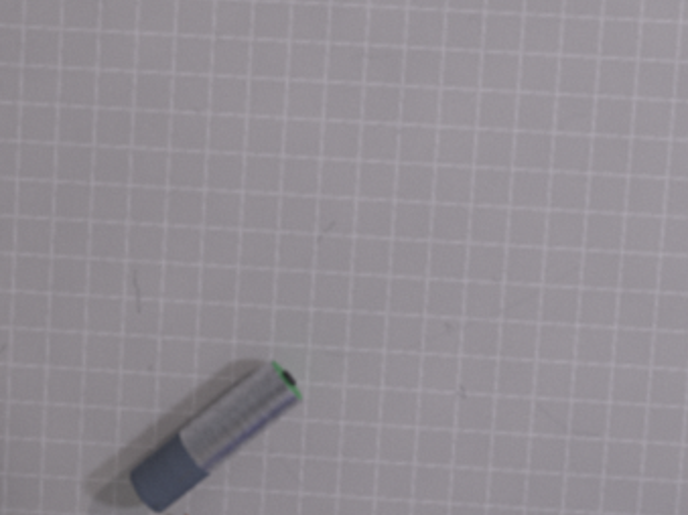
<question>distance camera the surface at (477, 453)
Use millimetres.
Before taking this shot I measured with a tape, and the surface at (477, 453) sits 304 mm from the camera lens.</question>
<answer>304 mm</answer>
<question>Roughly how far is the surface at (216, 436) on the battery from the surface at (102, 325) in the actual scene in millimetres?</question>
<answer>about 59 mm</answer>
